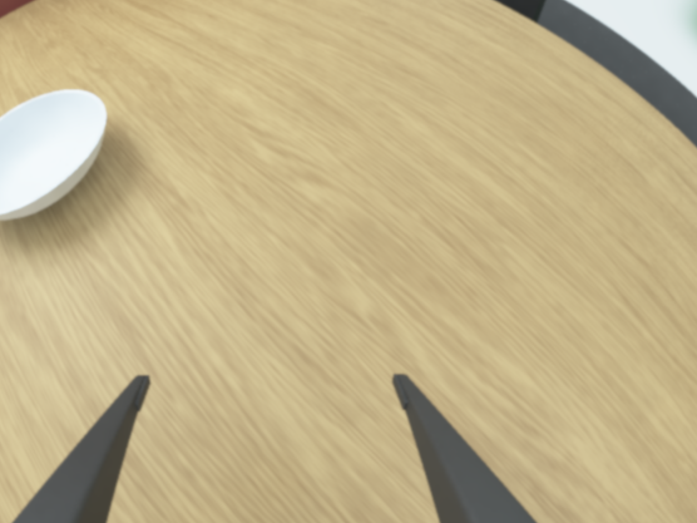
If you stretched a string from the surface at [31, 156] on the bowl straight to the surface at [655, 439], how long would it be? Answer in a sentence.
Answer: I'd say 53.9 centimetres.
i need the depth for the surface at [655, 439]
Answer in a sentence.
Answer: It's about 21.1 centimetres away.
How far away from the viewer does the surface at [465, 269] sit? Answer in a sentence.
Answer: It's about 25.7 centimetres away.
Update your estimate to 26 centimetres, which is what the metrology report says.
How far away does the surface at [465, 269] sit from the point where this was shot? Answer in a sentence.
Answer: The answer is 26 centimetres.
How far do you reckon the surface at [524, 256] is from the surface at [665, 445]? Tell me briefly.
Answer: 18.6 centimetres
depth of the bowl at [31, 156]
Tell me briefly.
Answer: Depth: 25.7 centimetres.
